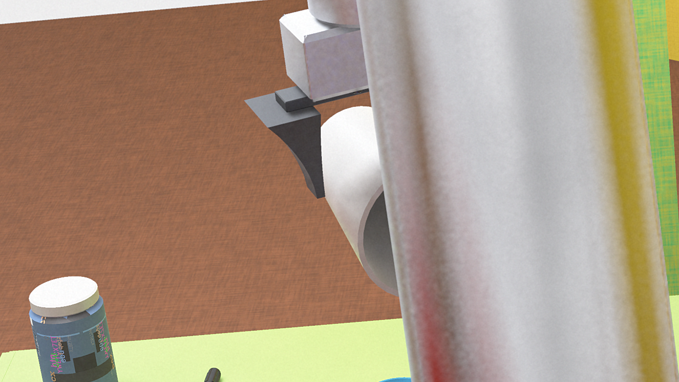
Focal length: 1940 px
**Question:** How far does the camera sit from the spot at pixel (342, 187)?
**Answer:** approx. 1012 mm

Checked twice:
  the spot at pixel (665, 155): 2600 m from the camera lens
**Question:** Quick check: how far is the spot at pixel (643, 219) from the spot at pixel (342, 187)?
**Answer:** approx. 463 mm

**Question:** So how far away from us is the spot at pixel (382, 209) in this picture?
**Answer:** approx. 1077 mm

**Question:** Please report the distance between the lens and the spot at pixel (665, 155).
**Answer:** About 2599 mm, going by the photo. Is 2600 m a typo?

